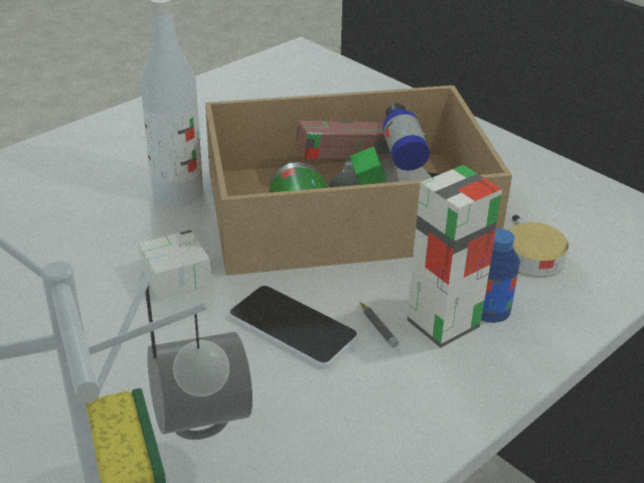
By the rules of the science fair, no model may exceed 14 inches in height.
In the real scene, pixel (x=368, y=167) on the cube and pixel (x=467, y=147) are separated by 6 inches, point to point.
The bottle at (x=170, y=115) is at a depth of 49 inches.
